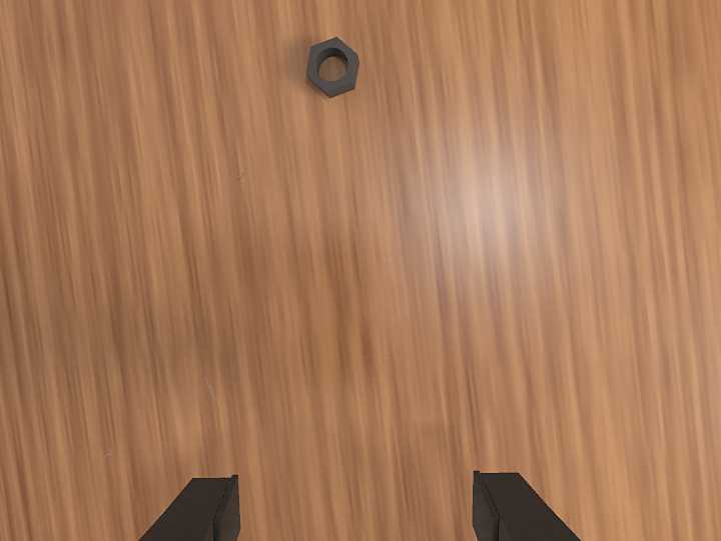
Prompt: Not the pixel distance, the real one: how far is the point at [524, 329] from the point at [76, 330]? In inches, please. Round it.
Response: Estimated: 5 in.

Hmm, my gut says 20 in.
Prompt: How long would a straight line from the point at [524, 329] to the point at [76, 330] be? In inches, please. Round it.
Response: 5 in

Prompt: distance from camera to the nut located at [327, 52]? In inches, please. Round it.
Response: Roughly 6 in from the viewpoint.

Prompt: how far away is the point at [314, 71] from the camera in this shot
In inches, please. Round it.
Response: The camera is 6 in from the point at [314, 71].

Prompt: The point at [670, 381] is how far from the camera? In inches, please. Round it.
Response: Estimated at 6 in.

